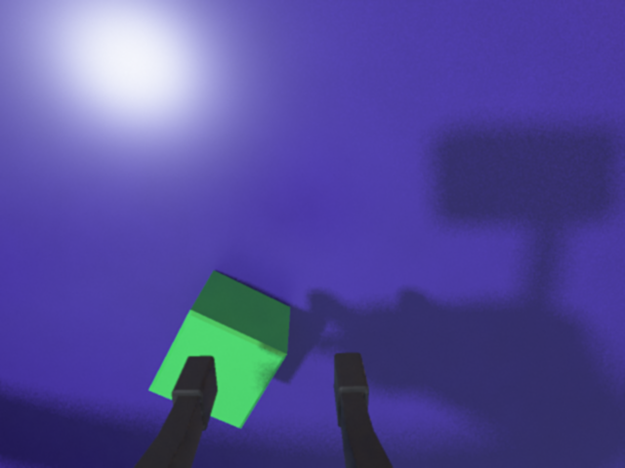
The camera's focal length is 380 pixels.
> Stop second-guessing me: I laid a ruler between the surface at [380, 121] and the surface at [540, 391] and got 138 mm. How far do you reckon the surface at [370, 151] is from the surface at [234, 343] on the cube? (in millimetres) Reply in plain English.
As the crow flies, the surface at [234, 343] on the cube to the surface at [370, 151] is 80 mm.
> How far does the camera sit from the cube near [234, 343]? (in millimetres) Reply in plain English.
The distance between the lens and the cube near [234, 343] is 119 mm.
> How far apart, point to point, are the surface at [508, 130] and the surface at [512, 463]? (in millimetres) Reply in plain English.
As the crow flies, the surface at [508, 130] to the surface at [512, 463] is 154 mm.
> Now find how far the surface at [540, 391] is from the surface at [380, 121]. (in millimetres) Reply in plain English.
The distance from the surface at [380, 121] to the surface at [540, 391] is 138 mm.
